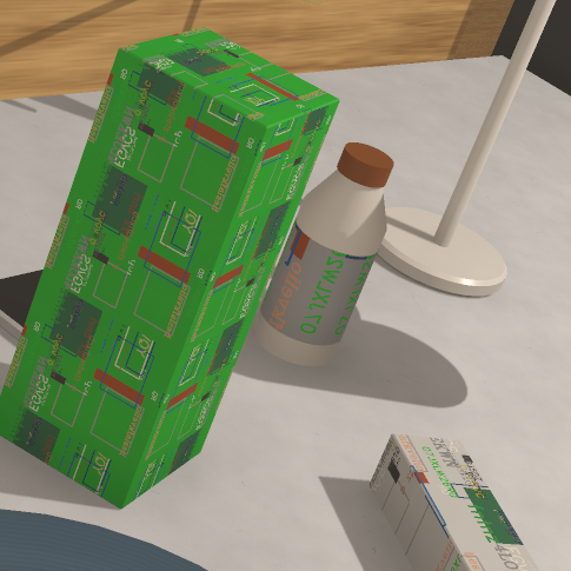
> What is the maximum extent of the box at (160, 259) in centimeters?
about 21.8 cm
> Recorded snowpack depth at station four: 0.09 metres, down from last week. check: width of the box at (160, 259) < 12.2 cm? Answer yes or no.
yes
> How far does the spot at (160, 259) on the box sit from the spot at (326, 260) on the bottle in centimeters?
about 20.9 cm
